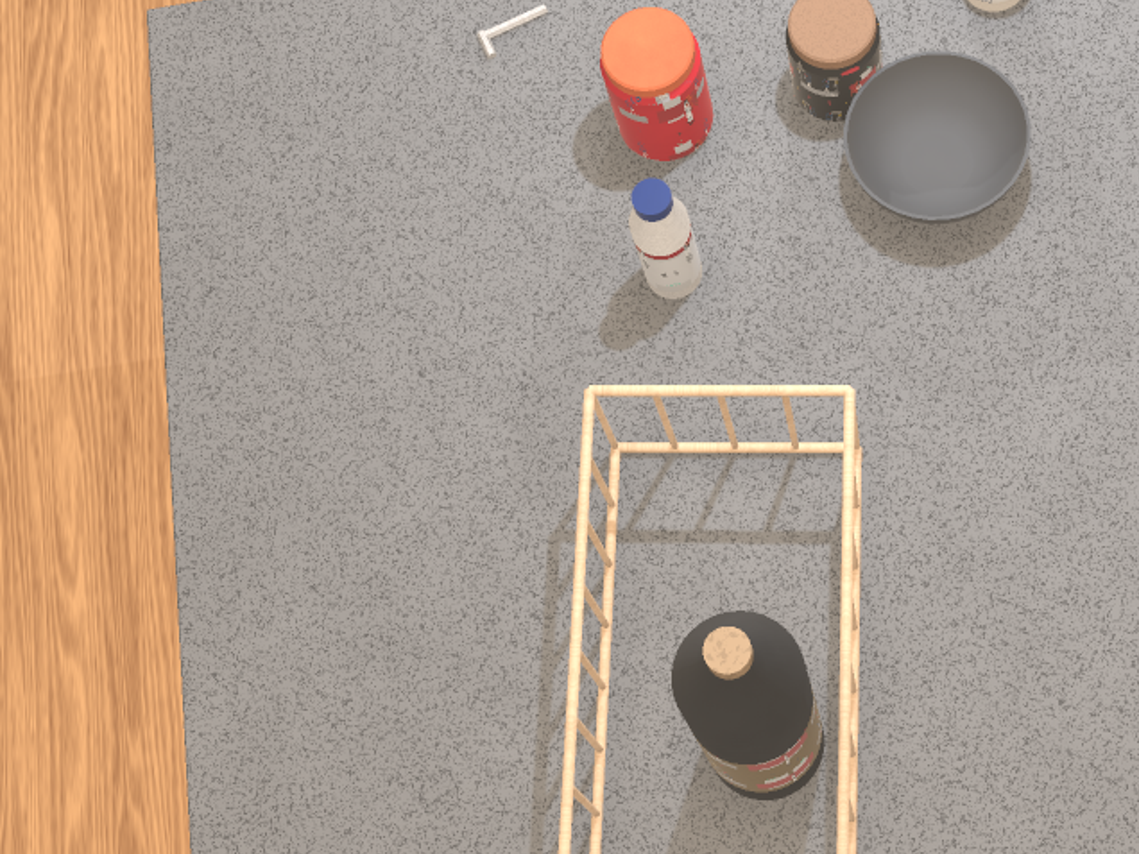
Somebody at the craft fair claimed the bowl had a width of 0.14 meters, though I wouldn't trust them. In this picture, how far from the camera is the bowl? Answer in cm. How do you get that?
Physical size: about 14.7 cm
Opposite edges: (844, 136), (1030, 136)
Apparent size = 1030 - 844 = 186 px
Focal length: about 2190 px
Depth = focal length * physical size / apparent size = 2190 * 14.7 / 186 = 173.1 cm
